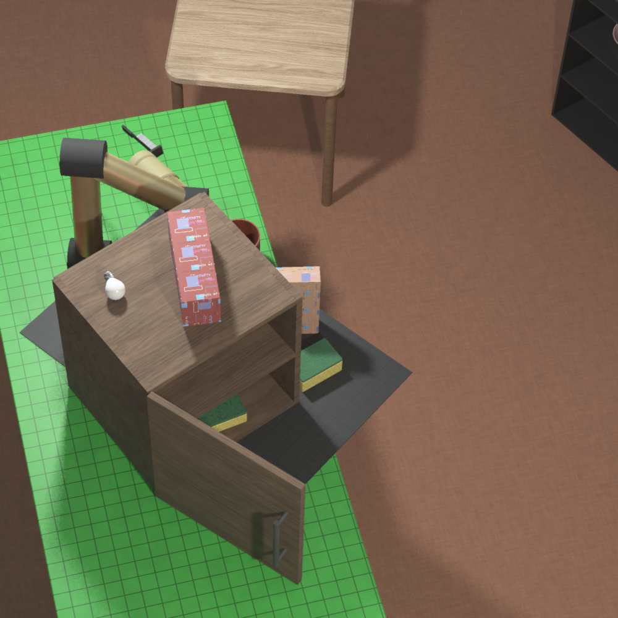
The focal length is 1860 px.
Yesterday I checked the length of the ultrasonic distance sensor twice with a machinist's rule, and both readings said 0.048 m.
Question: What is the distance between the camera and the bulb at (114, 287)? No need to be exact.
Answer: 3.4 m

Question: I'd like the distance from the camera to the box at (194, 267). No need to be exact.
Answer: 3.3 m

